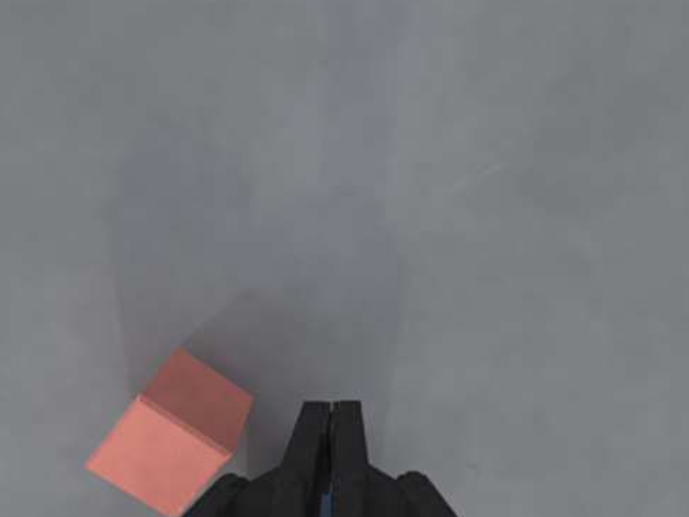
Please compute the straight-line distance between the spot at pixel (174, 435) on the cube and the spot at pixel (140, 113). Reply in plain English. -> Straight line: 0.109 m.
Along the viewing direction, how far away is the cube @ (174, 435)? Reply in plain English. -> Roughly 0.151 m.
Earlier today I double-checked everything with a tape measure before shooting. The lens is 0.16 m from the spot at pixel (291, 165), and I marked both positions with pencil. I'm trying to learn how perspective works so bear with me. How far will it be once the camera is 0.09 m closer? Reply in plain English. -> That comes to 0.07 m.
